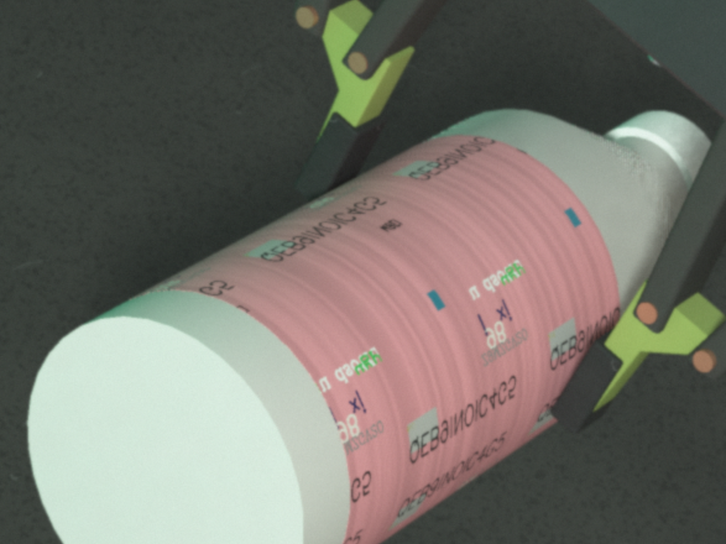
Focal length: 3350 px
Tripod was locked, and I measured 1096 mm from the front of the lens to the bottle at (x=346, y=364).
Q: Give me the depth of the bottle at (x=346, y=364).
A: 1096 mm.
